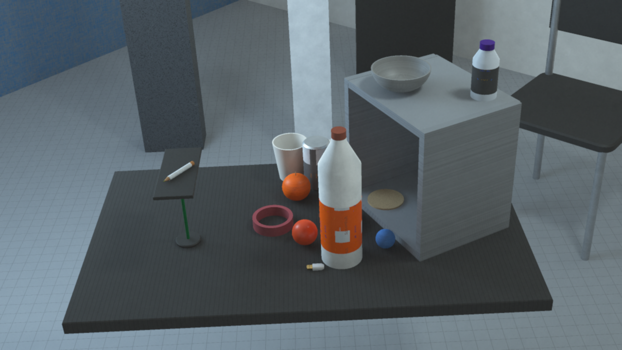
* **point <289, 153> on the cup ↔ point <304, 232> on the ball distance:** 0.27 meters
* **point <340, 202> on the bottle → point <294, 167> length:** 0.38 meters
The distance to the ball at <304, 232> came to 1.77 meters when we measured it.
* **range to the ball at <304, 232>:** 1.77 meters
